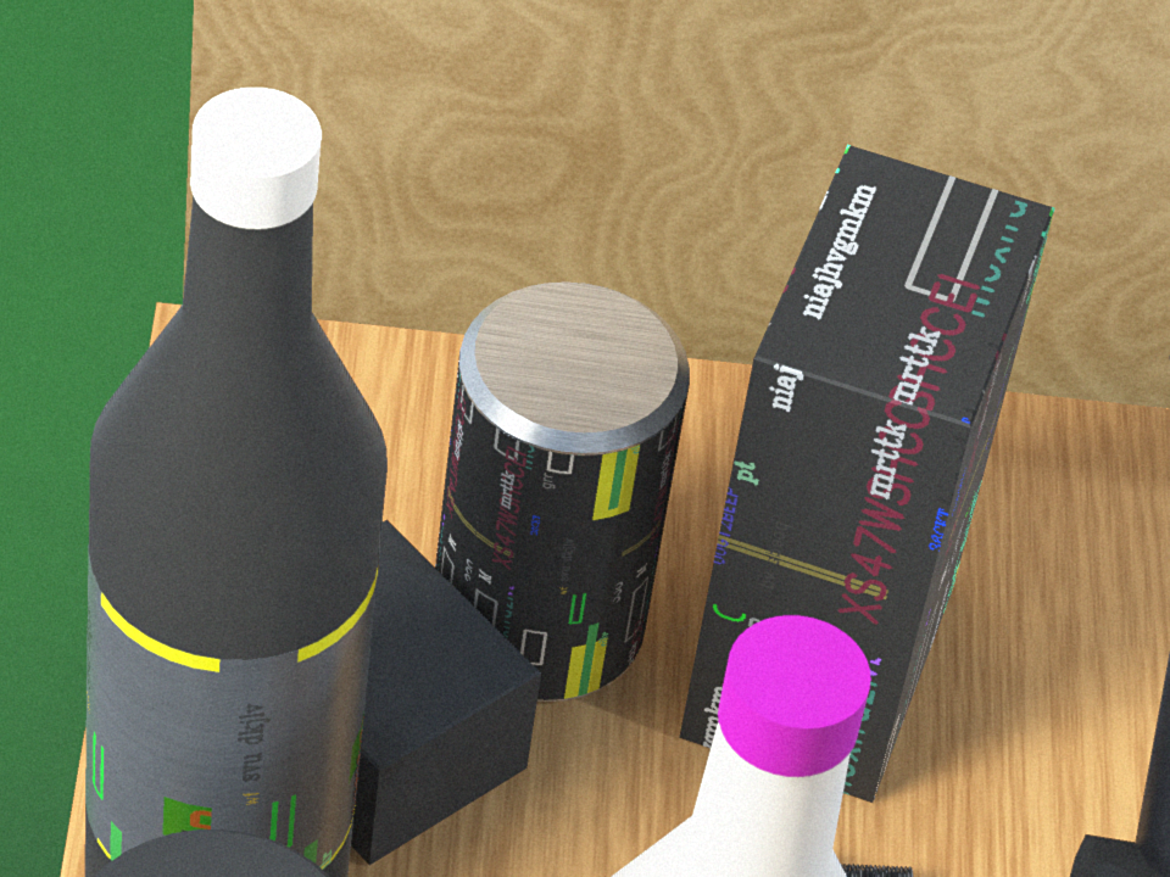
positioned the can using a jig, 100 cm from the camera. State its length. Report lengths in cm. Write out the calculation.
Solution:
Depth ≈ 100.0 cm (given)
Edges: (523, 655), (589, 284)
Span in pixels = sqrt((589 - 523)^2 + (655 - 284)^2) = 377 px
Focal length ≈ 4000 px
True span = depth * span in pixels / focal length = 100.0 * 377 / 4000 = 9.4 cm
